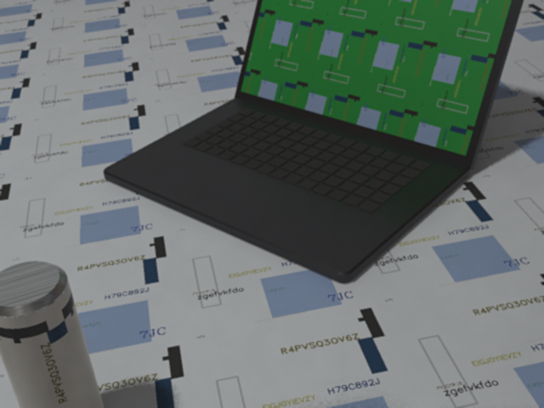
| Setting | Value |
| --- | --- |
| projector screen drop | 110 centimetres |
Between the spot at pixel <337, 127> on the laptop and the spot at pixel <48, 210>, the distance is 34 centimetres.
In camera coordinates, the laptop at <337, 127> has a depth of 88 centimetres.
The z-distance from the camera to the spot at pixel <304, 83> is 91 centimetres.
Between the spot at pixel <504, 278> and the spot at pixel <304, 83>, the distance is 37 centimetres.
